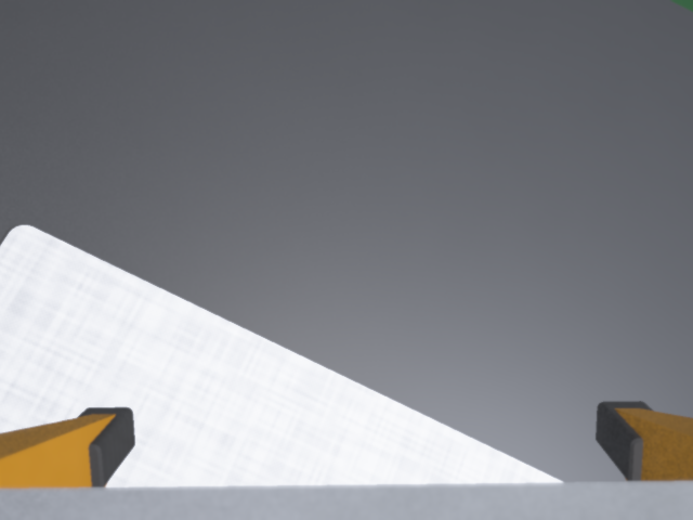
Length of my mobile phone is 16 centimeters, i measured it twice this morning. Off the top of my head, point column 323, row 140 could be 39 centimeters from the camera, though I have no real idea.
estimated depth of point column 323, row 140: 44 centimeters
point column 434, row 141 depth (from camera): 46 centimeters
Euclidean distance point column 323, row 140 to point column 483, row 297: 15 centimeters
